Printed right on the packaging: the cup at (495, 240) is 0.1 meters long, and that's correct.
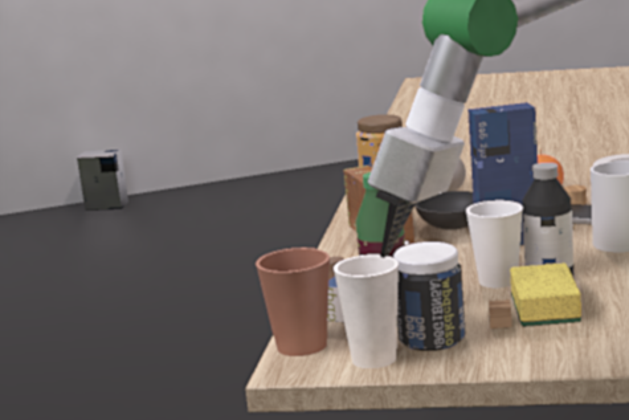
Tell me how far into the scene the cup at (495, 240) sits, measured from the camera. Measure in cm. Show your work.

True size = 10.0 cm (from the question)
Edge pixels: (493, 202), (493, 286)
Size in the image = 286 − 202 = 84 px
Focal length ≈ 1240 px
Depth = focal length × true size ÷ size in the image = 1240 × 10.0 ÷ 84 = 147.6 cm
